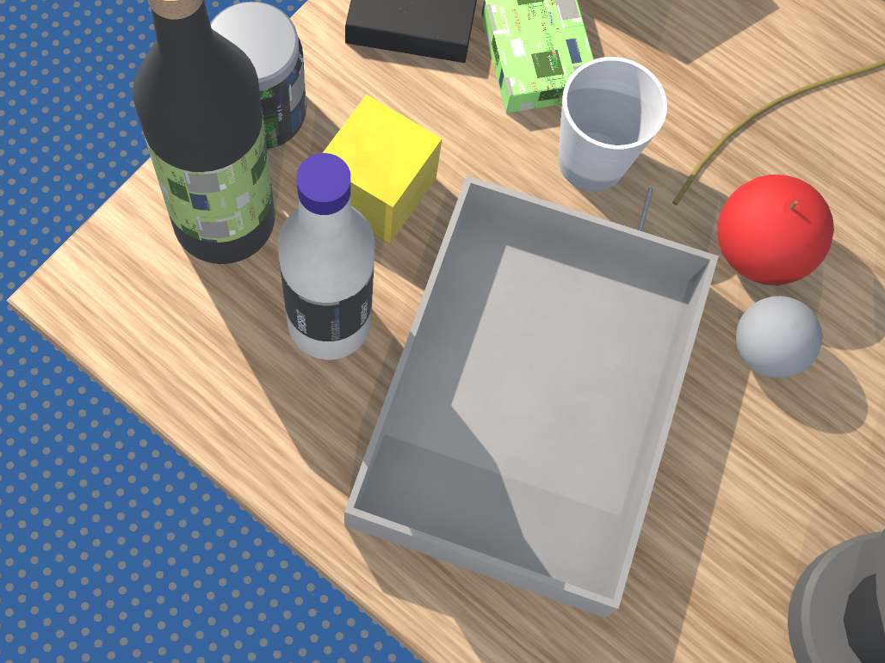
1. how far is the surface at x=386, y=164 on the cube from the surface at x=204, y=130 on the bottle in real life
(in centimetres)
about 18 centimeters
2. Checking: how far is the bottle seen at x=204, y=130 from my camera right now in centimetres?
about 76 centimeters
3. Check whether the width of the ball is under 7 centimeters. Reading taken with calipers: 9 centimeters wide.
no
